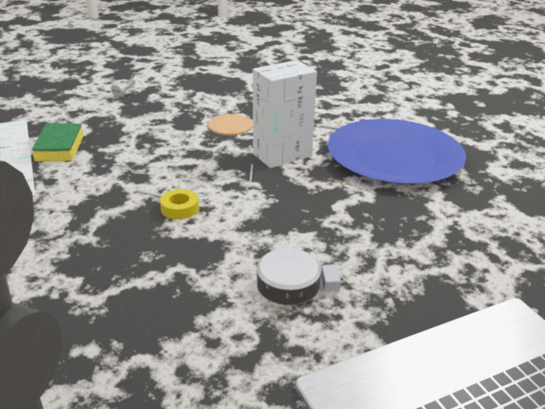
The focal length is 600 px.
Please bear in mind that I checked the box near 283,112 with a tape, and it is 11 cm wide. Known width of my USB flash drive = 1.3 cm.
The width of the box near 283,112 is 11 cm.
